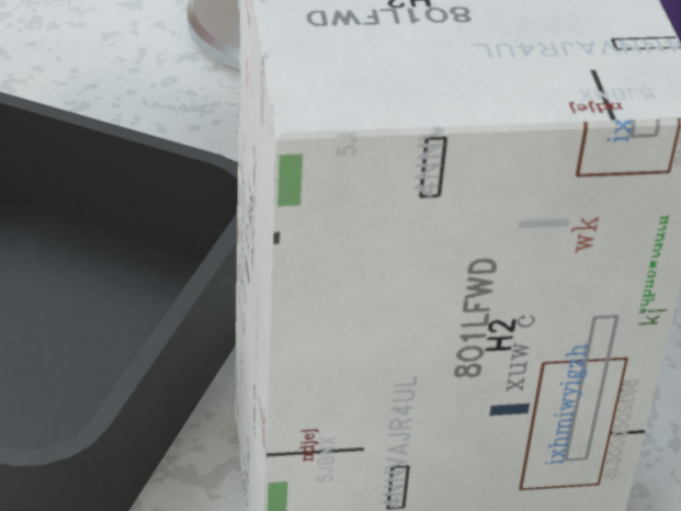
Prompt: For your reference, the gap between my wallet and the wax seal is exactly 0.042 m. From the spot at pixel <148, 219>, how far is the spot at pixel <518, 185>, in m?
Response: 0.178 m

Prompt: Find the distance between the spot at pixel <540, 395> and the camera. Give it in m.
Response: 0.307 m

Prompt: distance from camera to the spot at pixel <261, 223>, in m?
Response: 0.295 m

